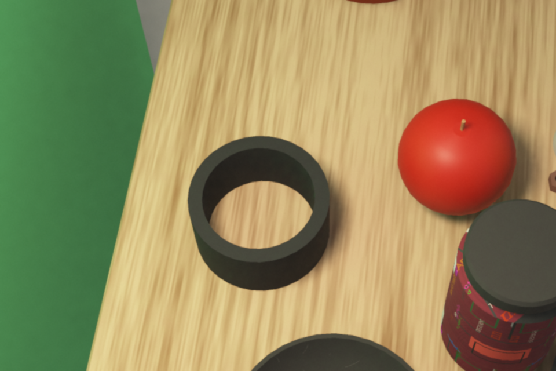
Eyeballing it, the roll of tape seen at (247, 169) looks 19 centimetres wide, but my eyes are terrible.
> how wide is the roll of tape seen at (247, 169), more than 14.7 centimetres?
nope
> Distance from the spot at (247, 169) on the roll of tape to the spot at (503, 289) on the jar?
approx. 23.4 centimetres
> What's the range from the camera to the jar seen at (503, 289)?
approx. 61.4 centimetres
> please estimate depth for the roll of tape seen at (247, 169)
approx. 78.2 centimetres
